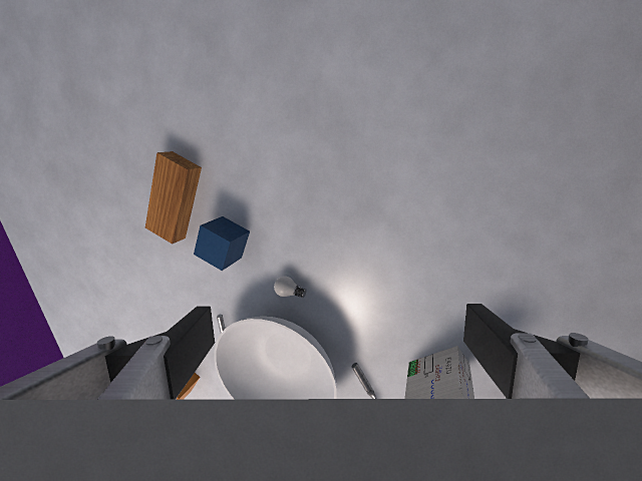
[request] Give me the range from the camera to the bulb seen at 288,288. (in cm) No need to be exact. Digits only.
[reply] 36
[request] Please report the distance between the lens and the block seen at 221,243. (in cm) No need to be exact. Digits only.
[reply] 35
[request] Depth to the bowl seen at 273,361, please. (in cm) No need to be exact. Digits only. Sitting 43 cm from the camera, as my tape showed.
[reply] 43
